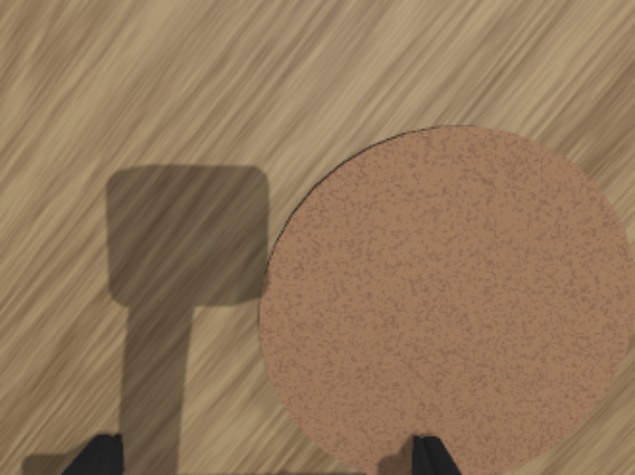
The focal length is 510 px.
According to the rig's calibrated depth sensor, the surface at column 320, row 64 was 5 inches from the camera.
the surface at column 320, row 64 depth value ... 5 inches
